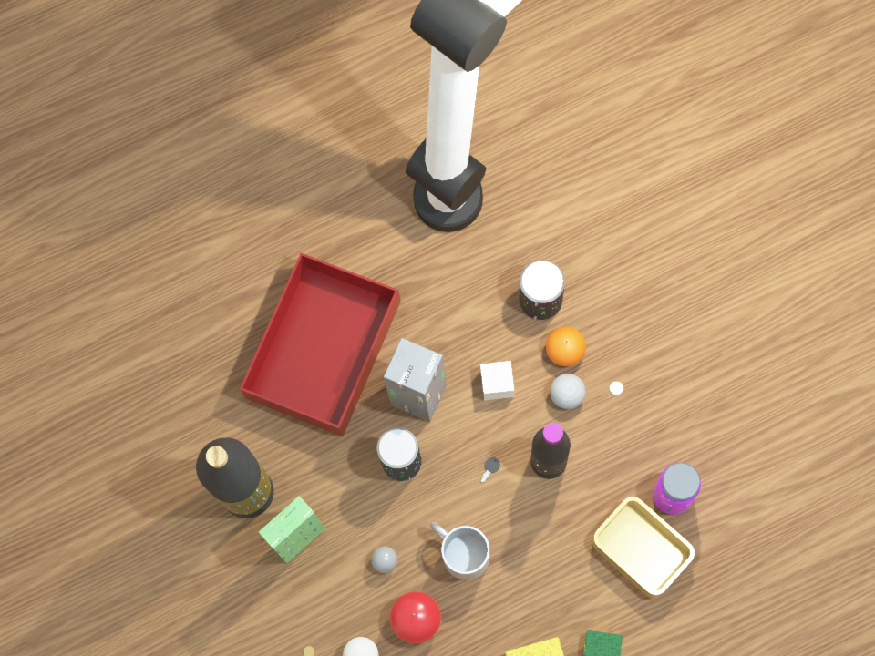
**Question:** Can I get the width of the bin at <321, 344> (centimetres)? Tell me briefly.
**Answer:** 19 cm wide.

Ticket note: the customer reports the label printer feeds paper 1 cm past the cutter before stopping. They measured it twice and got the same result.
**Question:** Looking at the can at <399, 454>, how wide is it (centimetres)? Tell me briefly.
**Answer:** 6 cm

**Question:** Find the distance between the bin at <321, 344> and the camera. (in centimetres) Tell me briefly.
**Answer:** The depth is 277 cm.

